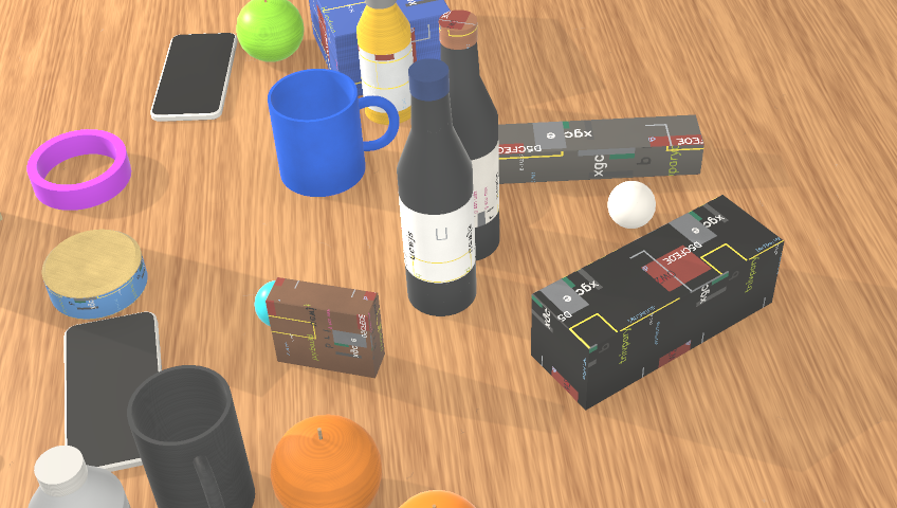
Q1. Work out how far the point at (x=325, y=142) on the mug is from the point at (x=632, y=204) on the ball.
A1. Roughly 11.1 inches.

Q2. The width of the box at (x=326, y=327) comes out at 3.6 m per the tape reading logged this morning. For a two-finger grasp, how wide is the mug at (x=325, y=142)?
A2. Roughly 4.7 inches.

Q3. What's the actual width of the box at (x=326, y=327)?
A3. That 3.6 m doesn't fit this picture. I'd estimate 3.6 inches.

